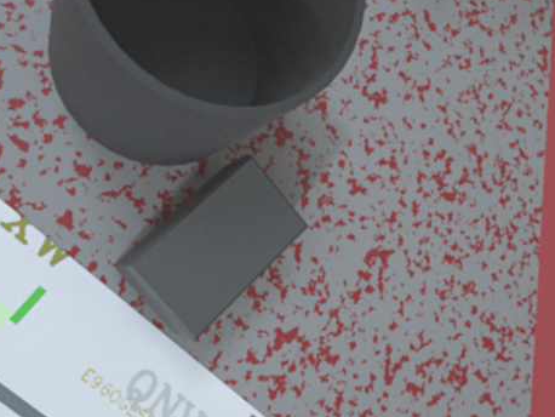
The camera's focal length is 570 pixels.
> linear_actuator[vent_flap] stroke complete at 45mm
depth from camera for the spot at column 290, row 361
240mm.
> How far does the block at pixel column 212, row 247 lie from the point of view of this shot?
198mm.
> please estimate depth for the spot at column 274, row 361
237mm.
